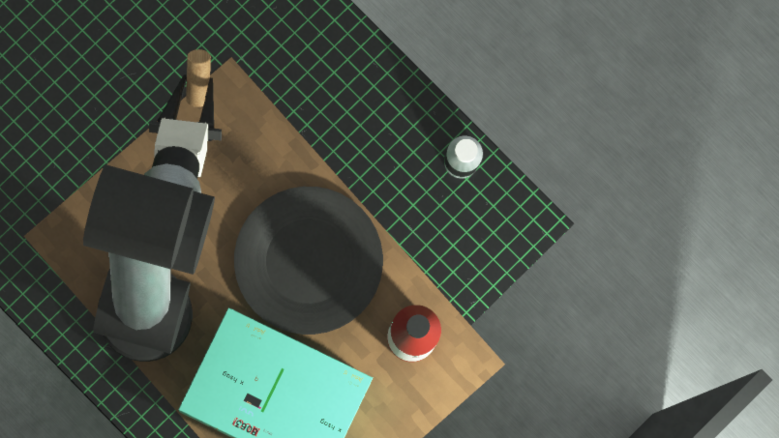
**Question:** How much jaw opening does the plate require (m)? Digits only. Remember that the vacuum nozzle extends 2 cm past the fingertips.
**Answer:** 0.2

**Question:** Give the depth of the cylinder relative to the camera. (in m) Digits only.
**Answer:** 3.7

